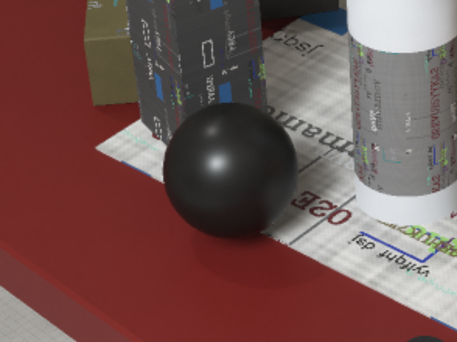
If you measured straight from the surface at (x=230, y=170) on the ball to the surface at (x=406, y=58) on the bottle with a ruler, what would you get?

82 mm.

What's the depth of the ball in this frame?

718 mm.

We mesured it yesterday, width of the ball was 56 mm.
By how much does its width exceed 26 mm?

30 mm.

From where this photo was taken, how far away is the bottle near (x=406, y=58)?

710 mm.

